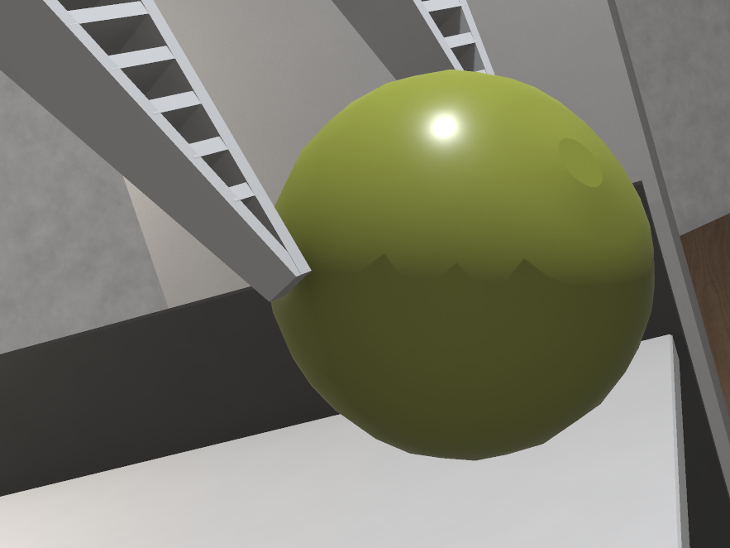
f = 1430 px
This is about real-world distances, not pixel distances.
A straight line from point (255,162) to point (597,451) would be 0.522 meters long.
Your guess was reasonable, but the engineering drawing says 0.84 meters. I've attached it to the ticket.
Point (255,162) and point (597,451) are 0.84 meters apart.
